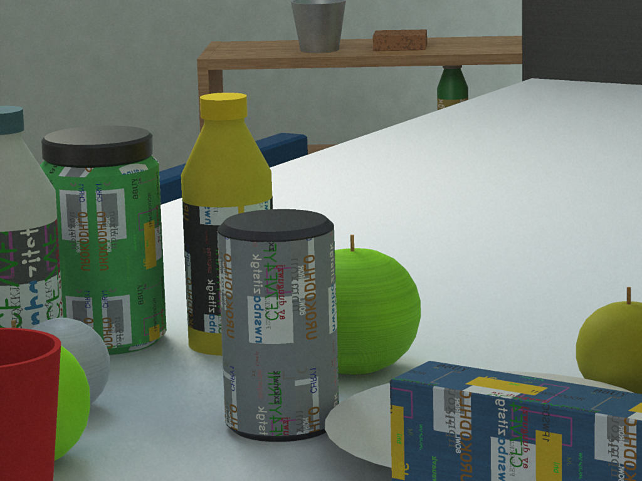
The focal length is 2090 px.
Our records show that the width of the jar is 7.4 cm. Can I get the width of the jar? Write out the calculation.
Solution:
True span: about 7.4 cm (as stated)
No estimate is needed, so the answer is 7.4 cm.
